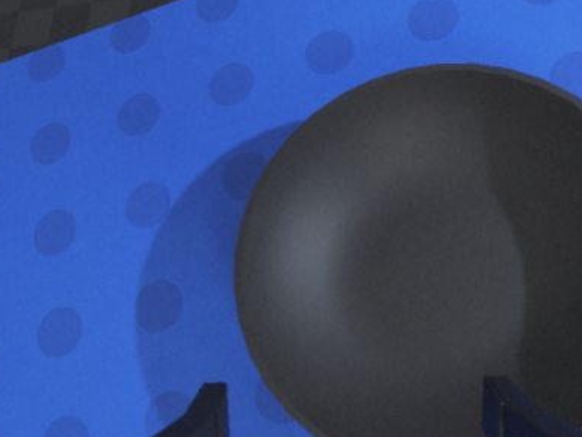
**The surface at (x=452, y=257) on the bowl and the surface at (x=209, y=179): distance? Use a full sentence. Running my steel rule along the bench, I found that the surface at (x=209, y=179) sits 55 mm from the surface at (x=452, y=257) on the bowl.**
The surface at (x=452, y=257) on the bowl and the surface at (x=209, y=179) are 55 mm apart.

